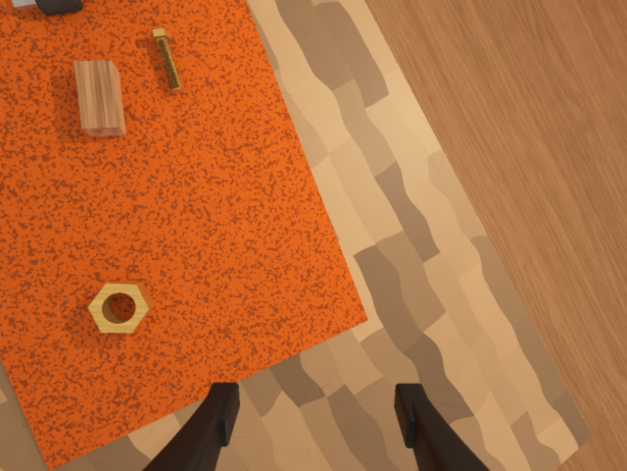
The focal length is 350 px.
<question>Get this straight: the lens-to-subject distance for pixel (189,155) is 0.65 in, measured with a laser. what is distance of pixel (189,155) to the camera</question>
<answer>0.65 in can't be right. It looks like about 12.5 in.</answer>
